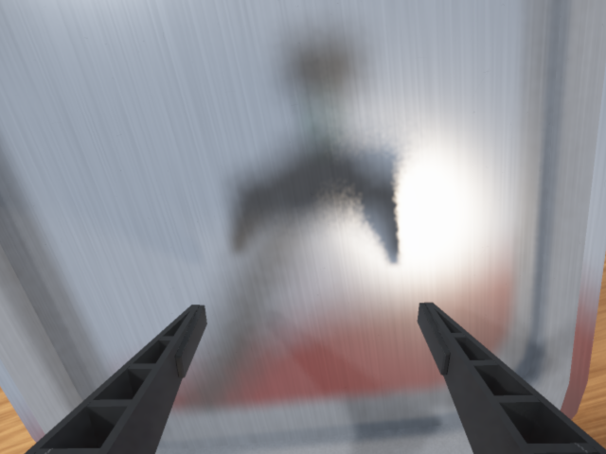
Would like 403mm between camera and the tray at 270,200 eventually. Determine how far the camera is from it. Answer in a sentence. It's 157mm away.
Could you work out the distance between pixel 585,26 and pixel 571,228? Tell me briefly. Roughly 68mm.
